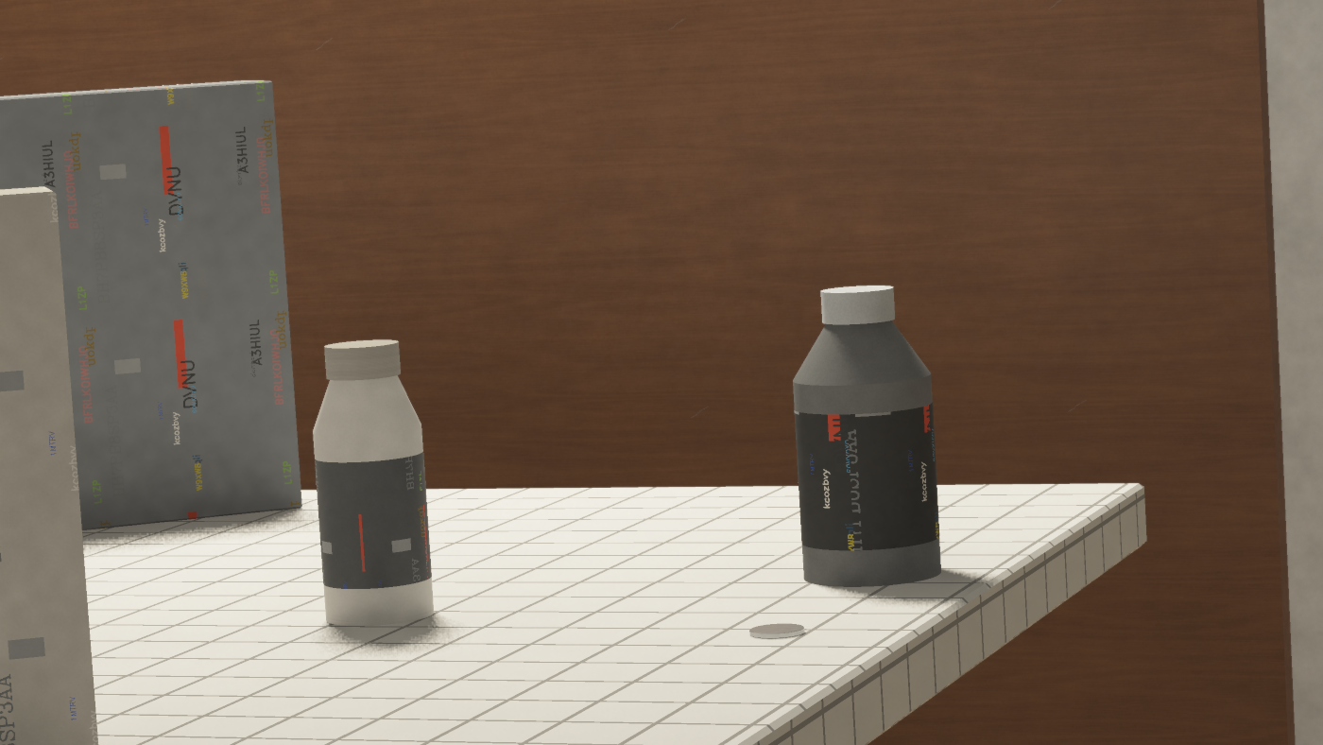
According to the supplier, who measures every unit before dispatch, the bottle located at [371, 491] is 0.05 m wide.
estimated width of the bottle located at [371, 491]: 0.05 m
